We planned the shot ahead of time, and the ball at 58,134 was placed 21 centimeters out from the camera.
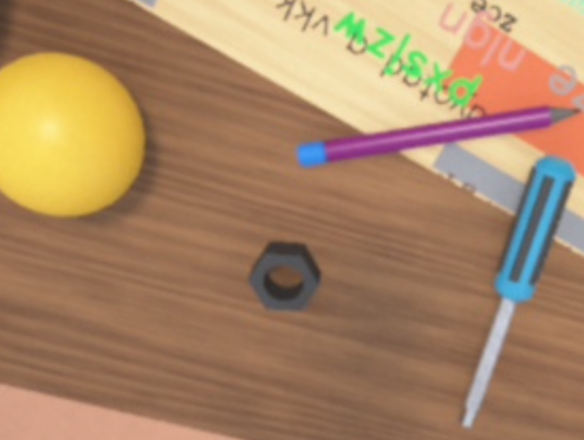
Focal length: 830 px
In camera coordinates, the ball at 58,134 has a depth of 21 centimeters.
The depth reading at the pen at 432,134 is 23.2 centimeters.
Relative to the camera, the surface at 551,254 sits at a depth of 24.8 centimeters.
